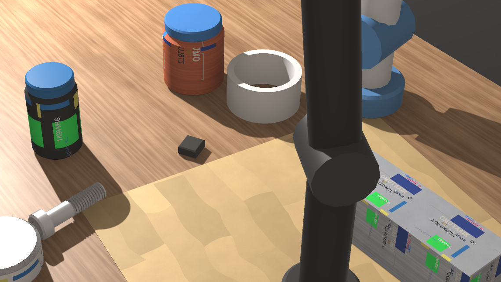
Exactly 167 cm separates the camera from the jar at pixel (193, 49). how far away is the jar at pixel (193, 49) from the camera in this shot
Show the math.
Depth = 167.0 cm (your figure)
So the depth is 167.0 cm.
